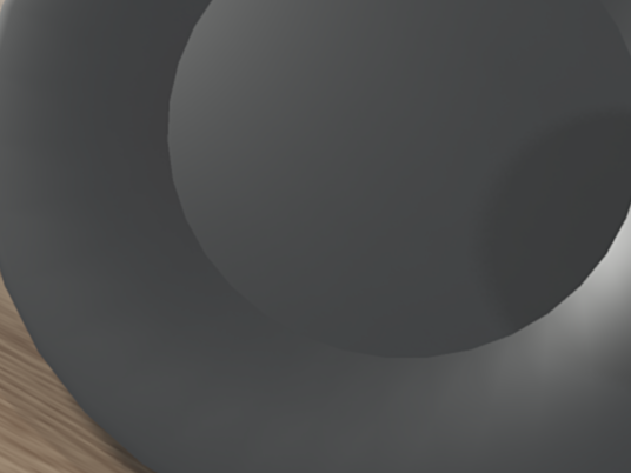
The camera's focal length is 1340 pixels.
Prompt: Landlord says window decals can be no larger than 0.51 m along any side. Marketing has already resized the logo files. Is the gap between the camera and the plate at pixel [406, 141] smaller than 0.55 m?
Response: Yes

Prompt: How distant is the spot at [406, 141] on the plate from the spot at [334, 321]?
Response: The distance is about 0.05 m.

